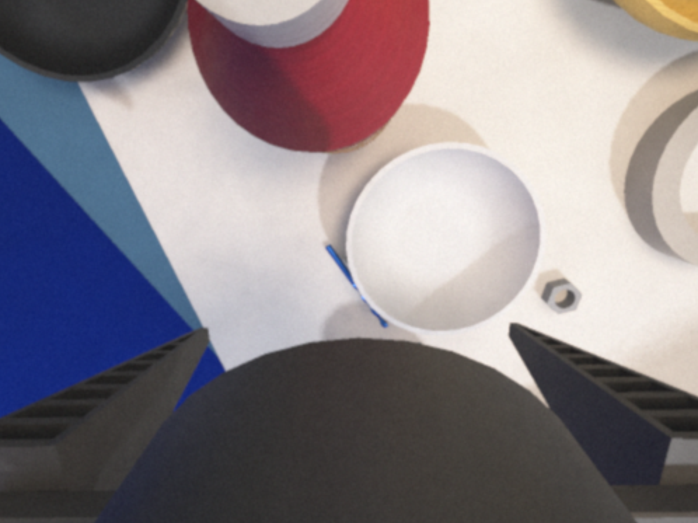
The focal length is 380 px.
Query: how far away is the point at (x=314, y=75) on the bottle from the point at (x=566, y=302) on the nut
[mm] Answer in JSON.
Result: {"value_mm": 231}
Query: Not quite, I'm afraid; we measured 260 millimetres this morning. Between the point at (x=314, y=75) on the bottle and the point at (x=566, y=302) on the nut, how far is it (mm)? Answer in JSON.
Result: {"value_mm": 260}
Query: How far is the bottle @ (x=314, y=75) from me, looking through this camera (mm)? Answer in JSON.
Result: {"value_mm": 96}
